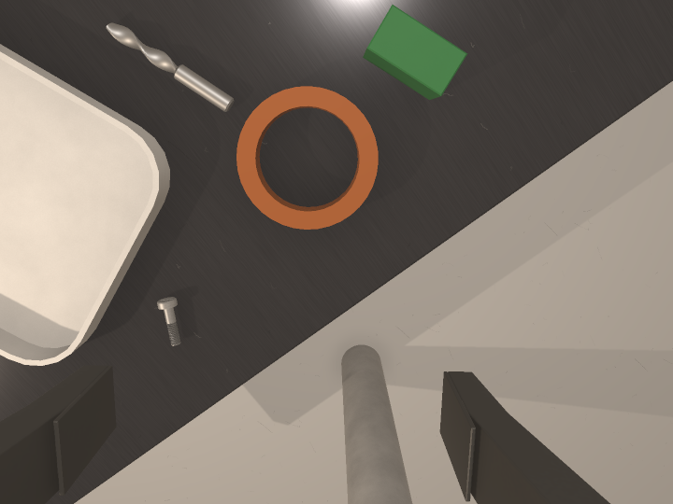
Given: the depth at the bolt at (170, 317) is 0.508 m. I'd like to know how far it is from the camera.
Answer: 0.508 m.
